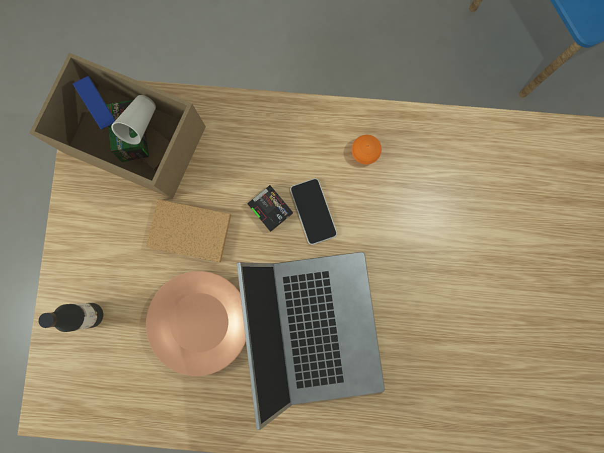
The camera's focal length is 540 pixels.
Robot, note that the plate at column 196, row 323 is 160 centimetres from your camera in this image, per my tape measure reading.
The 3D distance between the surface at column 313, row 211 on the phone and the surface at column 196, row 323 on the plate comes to 48 centimetres.
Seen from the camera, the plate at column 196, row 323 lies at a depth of 160 centimetres.
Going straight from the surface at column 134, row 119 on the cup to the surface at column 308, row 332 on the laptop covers 77 centimetres.
